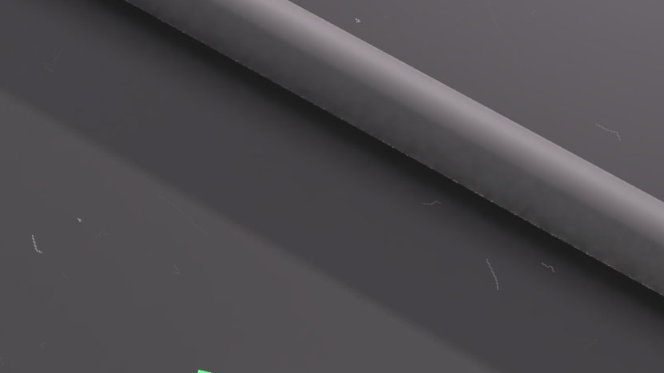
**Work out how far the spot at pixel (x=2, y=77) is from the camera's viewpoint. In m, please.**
approx. 0.577 meters

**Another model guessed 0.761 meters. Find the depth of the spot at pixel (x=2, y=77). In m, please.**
approx. 0.577 meters

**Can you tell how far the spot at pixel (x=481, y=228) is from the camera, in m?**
approx. 0.552 meters

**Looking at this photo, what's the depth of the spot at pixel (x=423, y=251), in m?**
approx. 0.55 meters

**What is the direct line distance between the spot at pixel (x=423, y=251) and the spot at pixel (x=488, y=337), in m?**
approx. 0.034 meters

